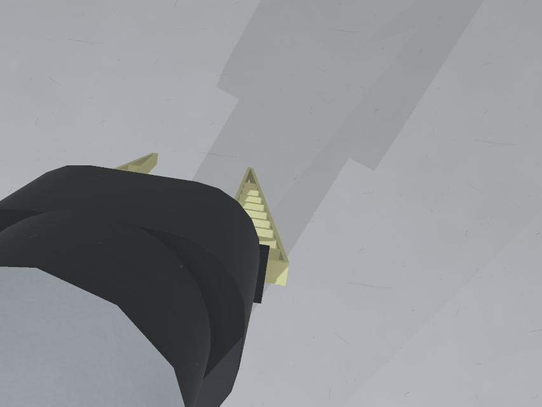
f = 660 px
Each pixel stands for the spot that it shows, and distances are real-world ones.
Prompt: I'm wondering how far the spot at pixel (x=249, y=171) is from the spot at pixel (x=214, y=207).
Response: I get 14.3 cm.

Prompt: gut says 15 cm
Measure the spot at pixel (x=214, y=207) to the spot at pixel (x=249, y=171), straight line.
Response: roughly 14.3 cm

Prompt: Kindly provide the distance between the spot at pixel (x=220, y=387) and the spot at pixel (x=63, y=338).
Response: Around 7.8 cm.

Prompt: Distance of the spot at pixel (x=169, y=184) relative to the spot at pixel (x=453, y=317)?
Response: About 34.8 cm.

